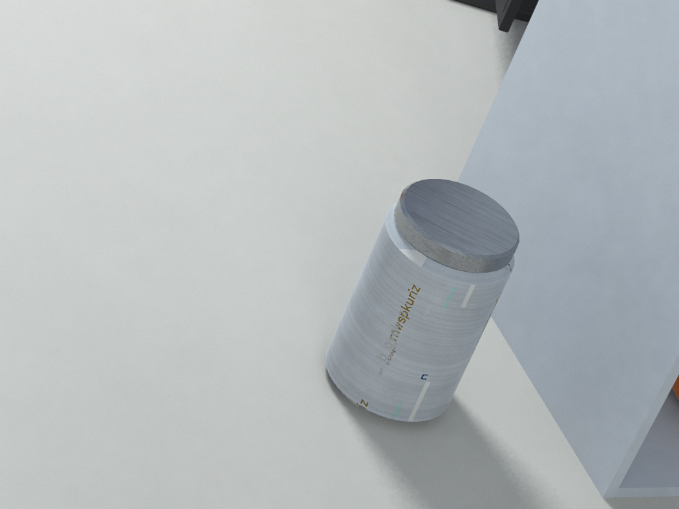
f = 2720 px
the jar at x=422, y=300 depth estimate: 174 cm
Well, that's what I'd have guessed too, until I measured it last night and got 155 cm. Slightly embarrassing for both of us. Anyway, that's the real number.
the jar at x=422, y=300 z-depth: 155 cm
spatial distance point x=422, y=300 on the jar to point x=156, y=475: 18 cm
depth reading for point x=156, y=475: 149 cm
